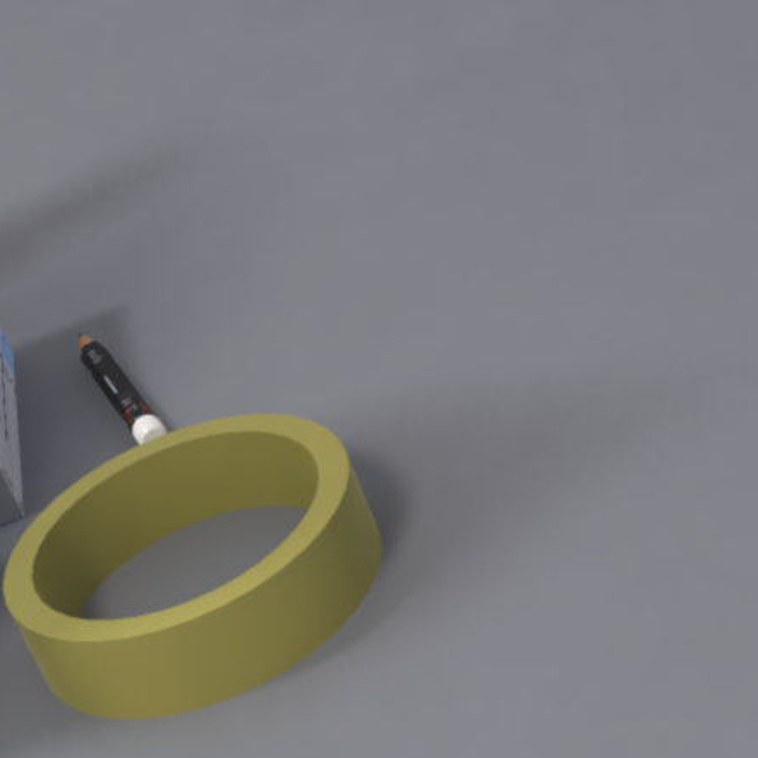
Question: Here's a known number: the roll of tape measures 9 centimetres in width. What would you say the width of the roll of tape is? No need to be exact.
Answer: 9 centimetres

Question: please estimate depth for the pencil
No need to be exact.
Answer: ~68 centimetres

